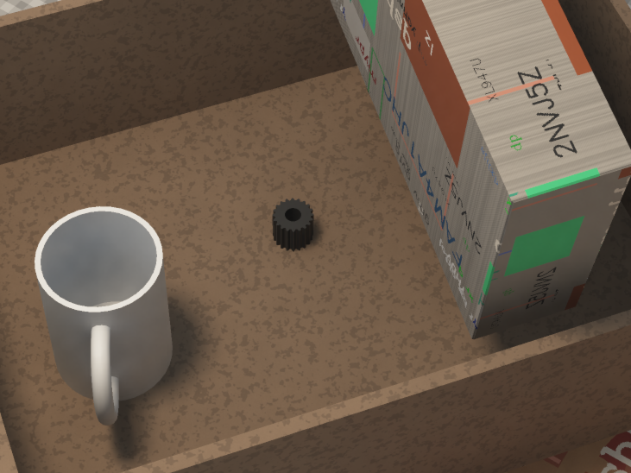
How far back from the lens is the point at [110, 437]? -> Estimated at 35.3 inches.
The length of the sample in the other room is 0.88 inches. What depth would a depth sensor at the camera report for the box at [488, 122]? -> About 28.6 inches from the camera.
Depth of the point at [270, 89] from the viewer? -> Depth: 41 inches.
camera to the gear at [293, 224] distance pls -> Depth: 37.6 inches.
